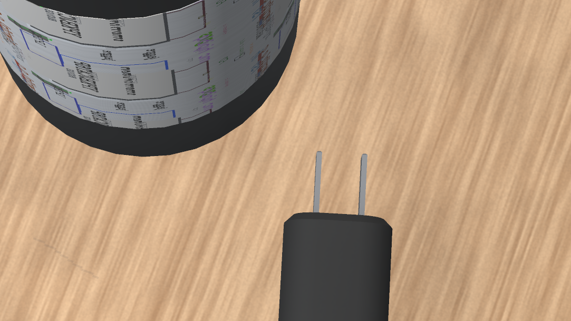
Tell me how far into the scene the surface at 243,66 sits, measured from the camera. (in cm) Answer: 52 centimetres
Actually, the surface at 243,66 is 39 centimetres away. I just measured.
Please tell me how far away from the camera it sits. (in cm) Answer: 39 centimetres
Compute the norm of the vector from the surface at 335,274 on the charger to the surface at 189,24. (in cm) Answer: 10 centimetres
